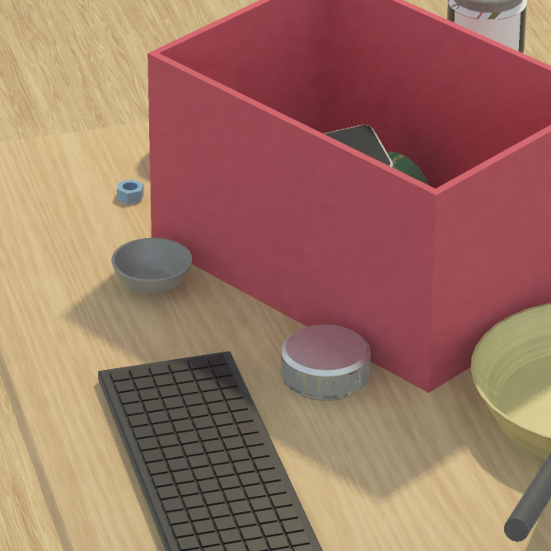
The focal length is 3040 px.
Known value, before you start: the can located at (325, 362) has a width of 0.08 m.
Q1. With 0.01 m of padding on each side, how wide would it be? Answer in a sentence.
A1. That comes to 0.1 m.

